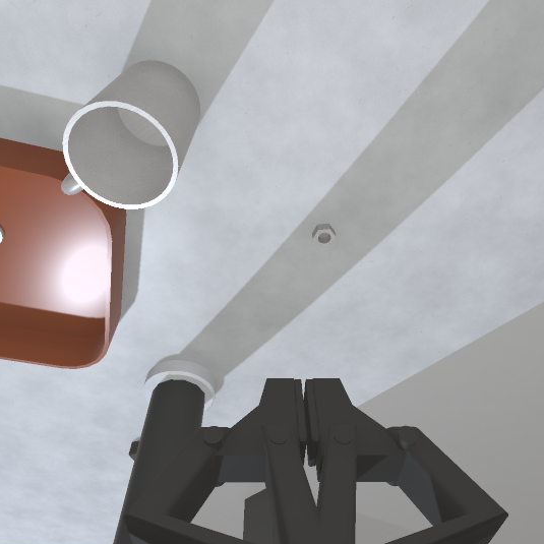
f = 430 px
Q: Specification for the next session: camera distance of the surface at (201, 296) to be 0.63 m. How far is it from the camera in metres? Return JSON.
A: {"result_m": 0.47}
